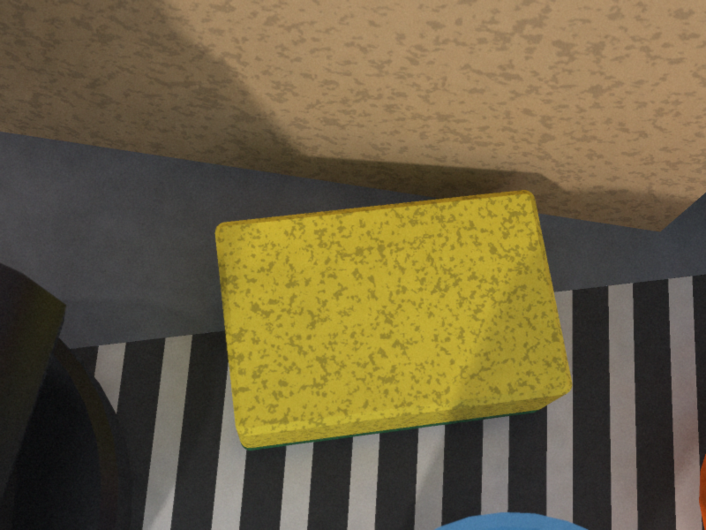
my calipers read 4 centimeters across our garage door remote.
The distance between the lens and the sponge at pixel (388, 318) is 28 centimeters.
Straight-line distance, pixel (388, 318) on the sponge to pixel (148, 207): 10 centimeters.
